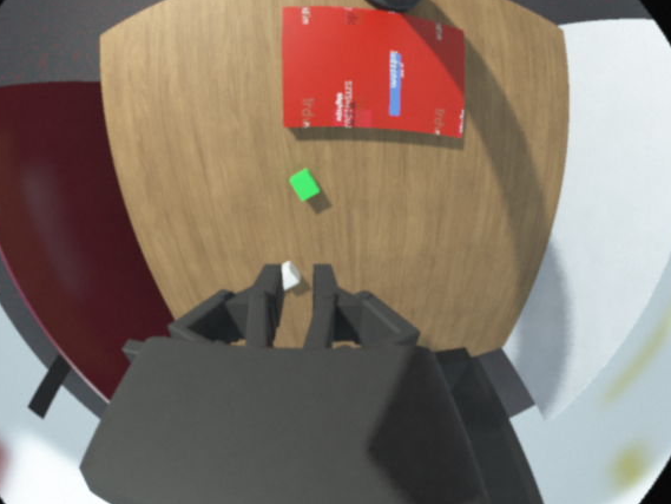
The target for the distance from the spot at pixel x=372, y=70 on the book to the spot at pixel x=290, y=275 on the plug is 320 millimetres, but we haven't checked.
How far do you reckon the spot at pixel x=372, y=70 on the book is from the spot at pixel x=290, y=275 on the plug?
303 millimetres
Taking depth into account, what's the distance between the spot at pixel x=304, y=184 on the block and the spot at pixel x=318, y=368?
280 millimetres
